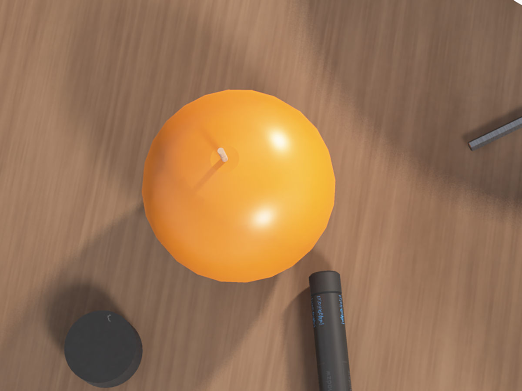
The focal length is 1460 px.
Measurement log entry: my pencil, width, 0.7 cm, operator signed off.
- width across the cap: 3.4 cm.
